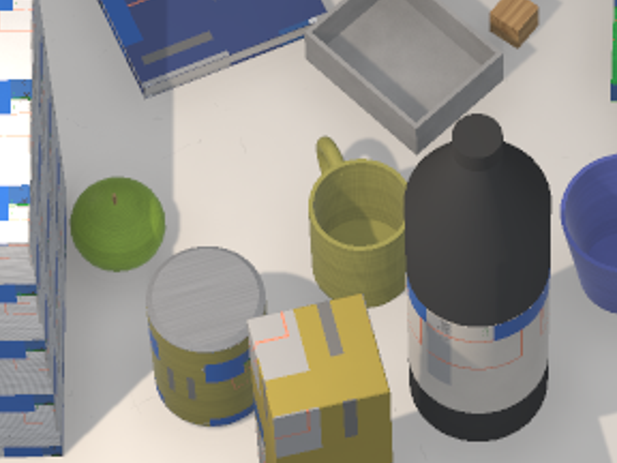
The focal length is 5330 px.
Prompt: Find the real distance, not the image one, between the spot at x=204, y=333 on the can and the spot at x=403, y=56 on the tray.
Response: 0.31 meters.

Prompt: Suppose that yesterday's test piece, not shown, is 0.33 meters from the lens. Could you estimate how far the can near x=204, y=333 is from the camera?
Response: 3.28 meters.

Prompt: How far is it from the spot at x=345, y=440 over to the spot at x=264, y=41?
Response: 0.38 meters.

